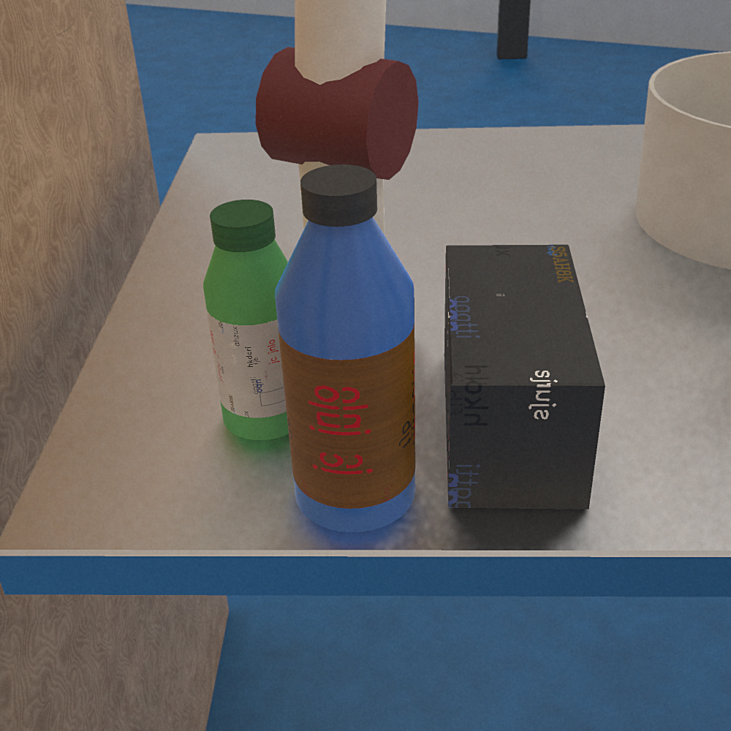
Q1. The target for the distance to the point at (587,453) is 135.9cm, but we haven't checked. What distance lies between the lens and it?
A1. 43.3cm

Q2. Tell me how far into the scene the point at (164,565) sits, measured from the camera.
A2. 44.4cm

